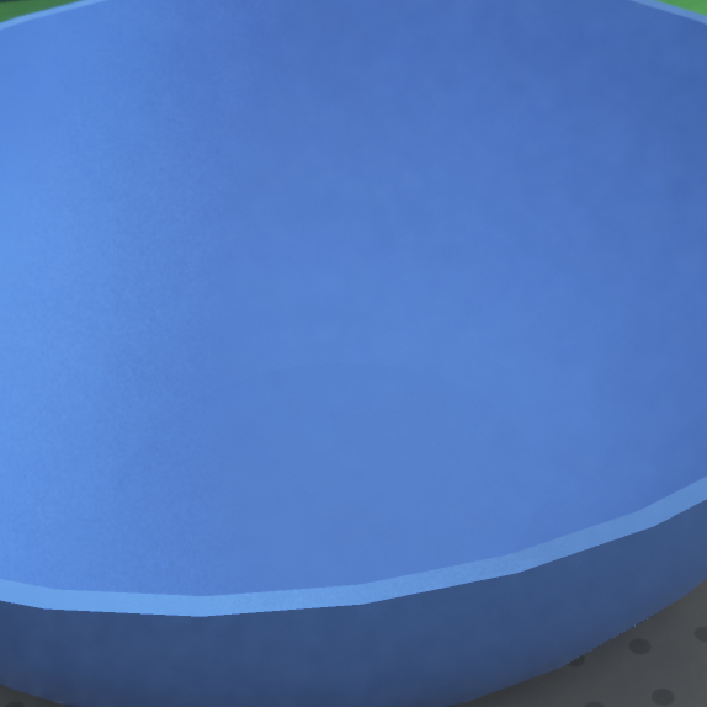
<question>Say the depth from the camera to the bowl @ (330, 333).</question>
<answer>11.7 inches.</answer>
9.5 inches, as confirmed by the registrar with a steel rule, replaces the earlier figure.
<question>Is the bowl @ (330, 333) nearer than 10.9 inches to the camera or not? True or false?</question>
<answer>True.</answer>
